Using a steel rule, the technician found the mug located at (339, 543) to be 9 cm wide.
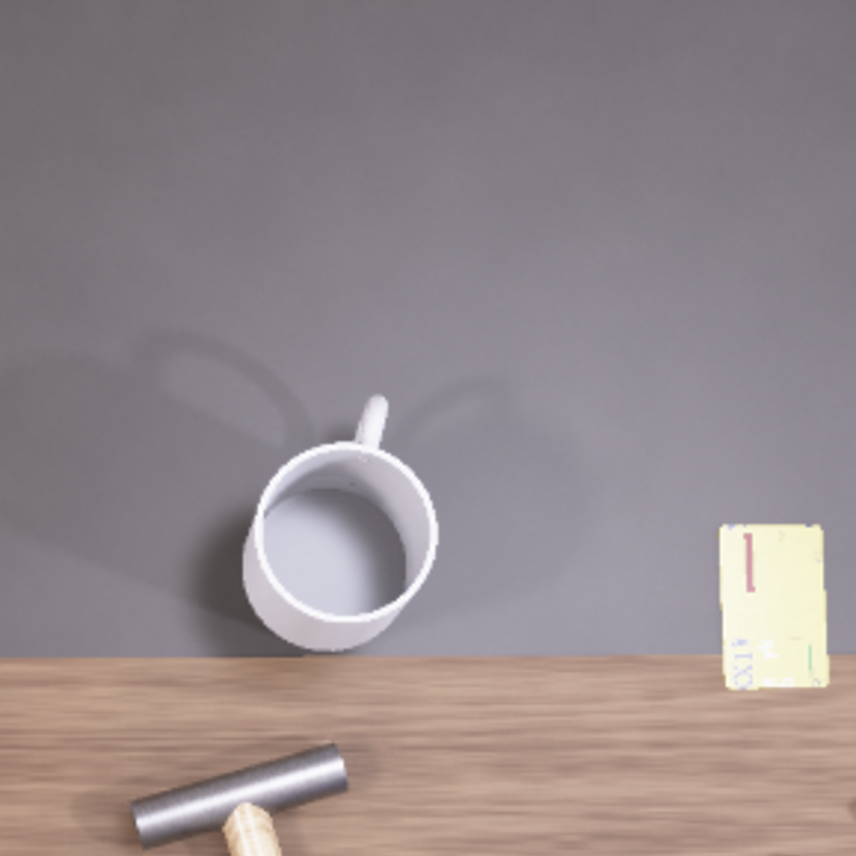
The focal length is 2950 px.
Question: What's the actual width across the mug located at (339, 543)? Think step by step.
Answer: Physical size = 9.0 cm (your figure)
No estimate is needed, so the answer is 9.0 cm.
